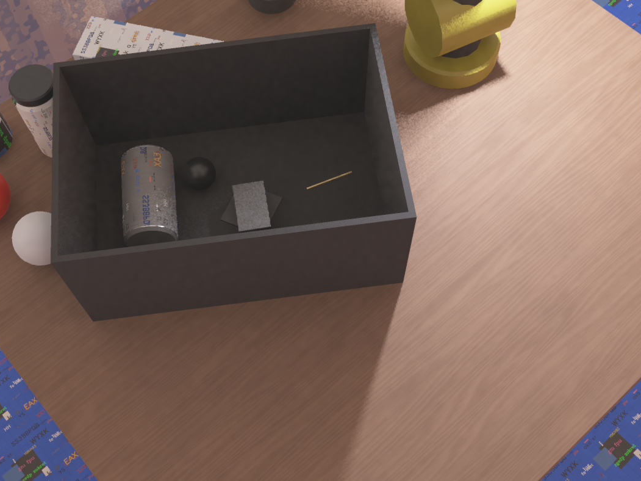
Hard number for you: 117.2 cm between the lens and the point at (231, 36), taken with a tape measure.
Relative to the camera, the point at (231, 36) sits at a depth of 117.2 cm.
